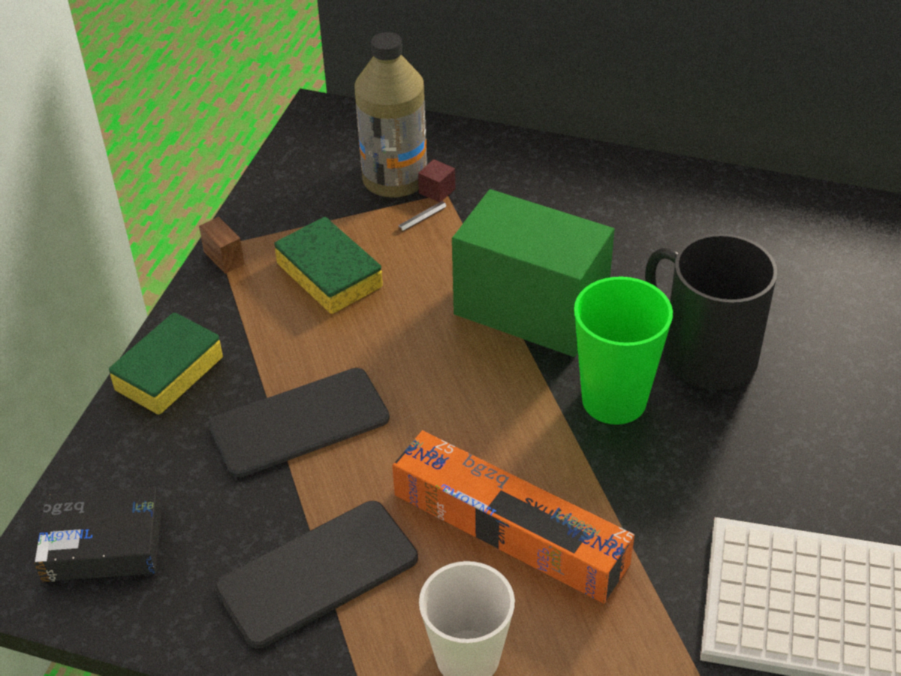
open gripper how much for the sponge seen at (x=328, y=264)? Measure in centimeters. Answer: 6.9 cm or so.
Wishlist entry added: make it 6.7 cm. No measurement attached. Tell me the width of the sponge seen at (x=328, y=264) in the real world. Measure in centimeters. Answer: The sponge seen at (x=328, y=264): about 6.9 cm.
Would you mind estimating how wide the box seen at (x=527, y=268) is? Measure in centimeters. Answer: Around 13 cm, I'd say.
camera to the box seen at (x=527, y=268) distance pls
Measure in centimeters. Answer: The box seen at (x=527, y=268) sits about 120.9 cm away.
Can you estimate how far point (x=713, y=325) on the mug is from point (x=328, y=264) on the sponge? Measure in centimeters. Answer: Around 37.9 cm, point to point.
